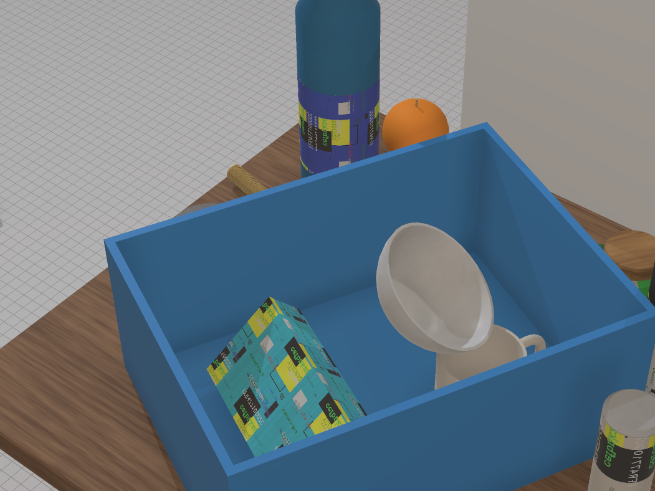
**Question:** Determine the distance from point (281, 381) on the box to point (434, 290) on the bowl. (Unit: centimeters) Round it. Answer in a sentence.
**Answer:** The distance is about 17 cm.

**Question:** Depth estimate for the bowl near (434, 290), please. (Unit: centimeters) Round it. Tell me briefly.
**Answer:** Roughly 132 cm.

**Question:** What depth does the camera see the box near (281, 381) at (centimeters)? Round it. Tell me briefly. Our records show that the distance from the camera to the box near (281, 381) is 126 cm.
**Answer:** Depth: 126 cm.

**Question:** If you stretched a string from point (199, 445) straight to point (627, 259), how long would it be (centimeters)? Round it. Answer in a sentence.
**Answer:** It comes to 42 cm.

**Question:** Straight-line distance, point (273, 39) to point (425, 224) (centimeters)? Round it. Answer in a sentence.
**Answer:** It comes to 213 cm.

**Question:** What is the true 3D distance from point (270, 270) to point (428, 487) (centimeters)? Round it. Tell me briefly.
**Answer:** 29 cm

